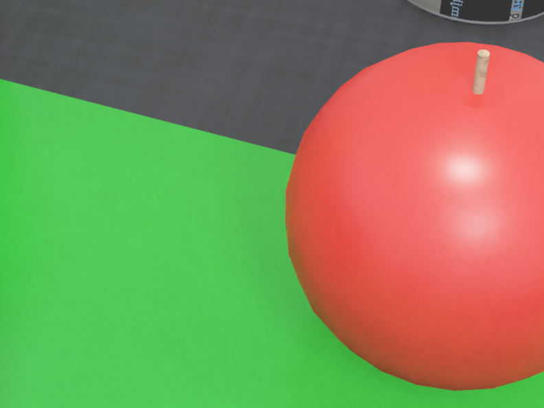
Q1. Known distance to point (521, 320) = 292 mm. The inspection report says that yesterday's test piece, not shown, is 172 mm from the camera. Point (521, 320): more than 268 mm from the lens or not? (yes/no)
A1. Yes

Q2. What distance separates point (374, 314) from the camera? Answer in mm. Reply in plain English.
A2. Point (374, 314) sits 299 mm from the camera.

